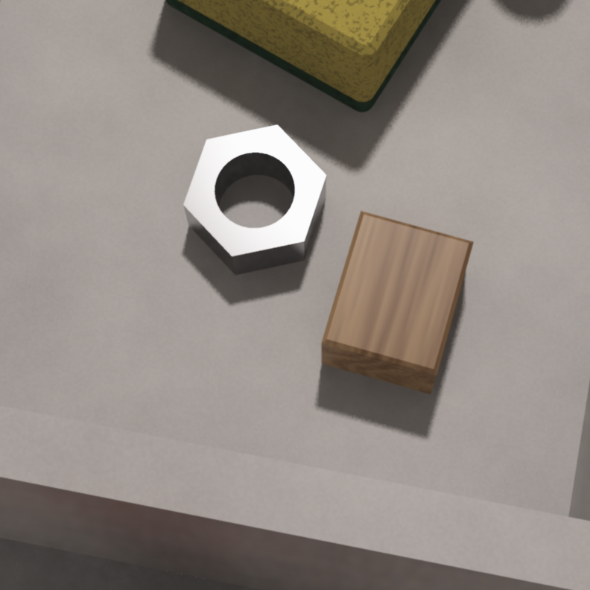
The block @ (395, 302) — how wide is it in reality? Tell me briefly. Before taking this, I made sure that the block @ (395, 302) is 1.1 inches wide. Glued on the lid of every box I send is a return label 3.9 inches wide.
1.1 inches
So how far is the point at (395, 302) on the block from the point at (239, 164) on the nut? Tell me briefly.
It comes to 2.2 inches.
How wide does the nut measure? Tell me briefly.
1.4 inches wide.
